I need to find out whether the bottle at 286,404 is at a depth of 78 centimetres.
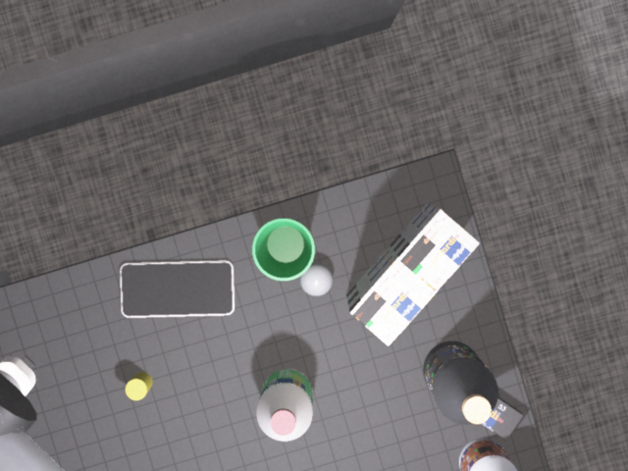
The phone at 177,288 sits 186 centimetres from the camera.
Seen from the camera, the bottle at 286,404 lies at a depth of 170 centimetres.
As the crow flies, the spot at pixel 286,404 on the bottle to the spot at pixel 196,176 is 87 centimetres.
